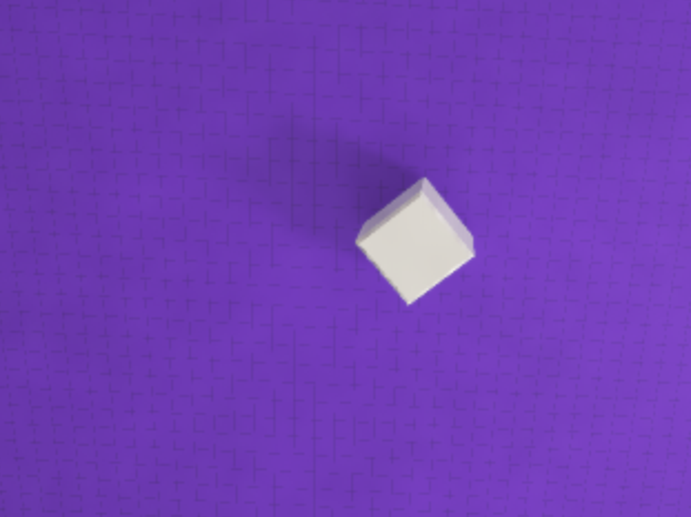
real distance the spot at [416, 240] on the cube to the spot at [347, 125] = 57 mm
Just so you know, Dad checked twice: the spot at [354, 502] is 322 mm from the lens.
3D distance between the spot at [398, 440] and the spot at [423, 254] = 97 mm
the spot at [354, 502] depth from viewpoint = 322 mm
